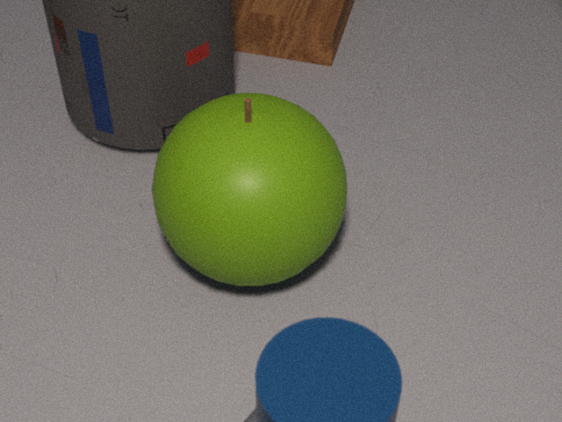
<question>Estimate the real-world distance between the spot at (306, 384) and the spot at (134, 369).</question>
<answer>17.8 cm.</answer>
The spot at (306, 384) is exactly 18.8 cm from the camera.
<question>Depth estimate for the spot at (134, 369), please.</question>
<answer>36.2 cm.</answer>
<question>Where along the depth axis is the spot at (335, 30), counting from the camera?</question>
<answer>49 cm.</answer>
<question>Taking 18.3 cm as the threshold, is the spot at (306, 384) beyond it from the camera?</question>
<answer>Yep.</answer>
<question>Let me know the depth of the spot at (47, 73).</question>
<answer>49.8 cm.</answer>
